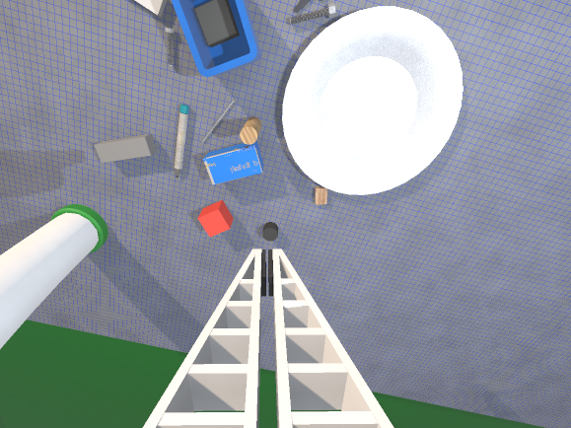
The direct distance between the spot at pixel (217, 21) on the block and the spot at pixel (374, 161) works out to 11.1 inches.
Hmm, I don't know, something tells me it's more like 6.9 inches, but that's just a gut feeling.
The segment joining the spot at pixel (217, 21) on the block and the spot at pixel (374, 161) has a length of 11.1 inches.
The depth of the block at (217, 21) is 14.3 inches.
